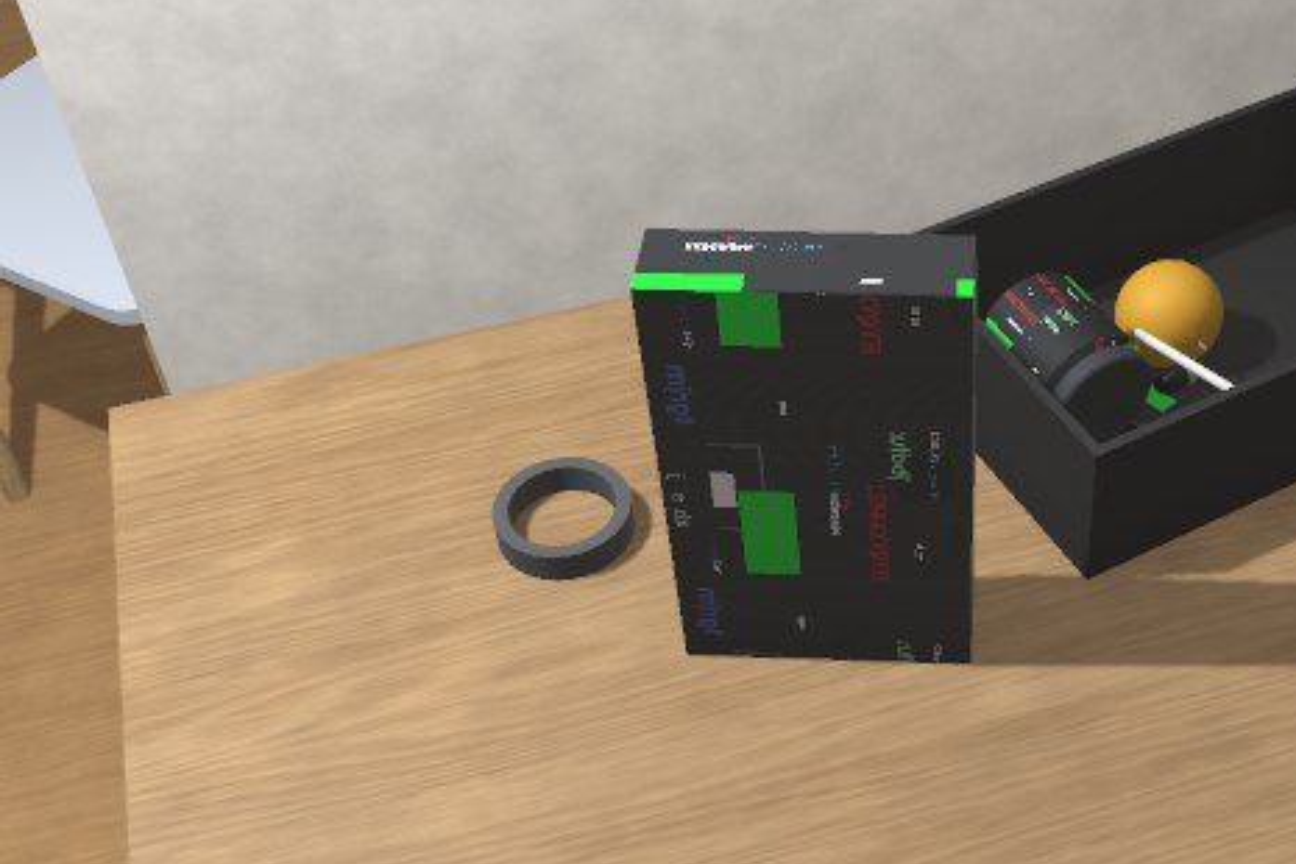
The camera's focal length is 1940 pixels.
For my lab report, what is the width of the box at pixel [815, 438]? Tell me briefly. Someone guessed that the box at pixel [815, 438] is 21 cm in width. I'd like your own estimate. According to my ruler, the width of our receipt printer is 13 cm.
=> About 18.9 cm across.
